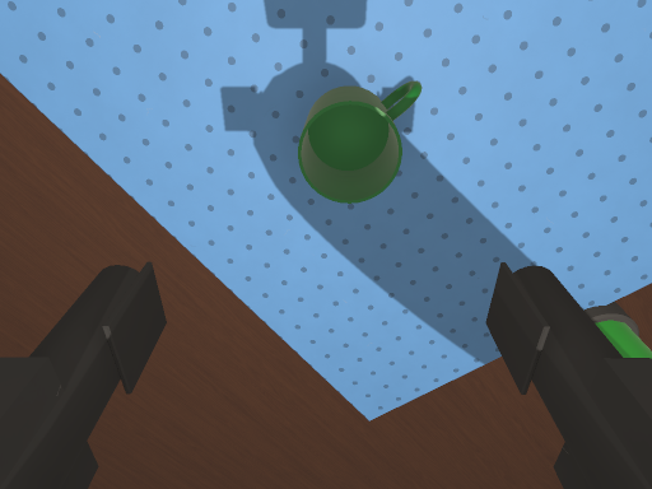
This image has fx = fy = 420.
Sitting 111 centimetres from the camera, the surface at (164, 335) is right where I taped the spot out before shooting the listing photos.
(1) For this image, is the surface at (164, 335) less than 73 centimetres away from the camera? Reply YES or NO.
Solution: NO
